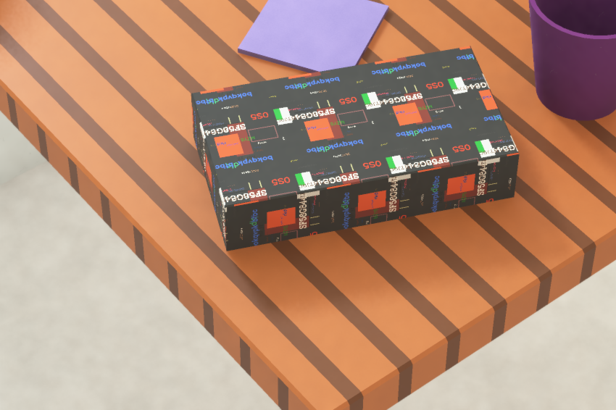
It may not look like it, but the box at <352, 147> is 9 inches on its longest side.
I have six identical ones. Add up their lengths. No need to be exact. 54 inches
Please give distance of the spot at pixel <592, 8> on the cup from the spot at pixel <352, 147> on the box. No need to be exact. about 10 inches
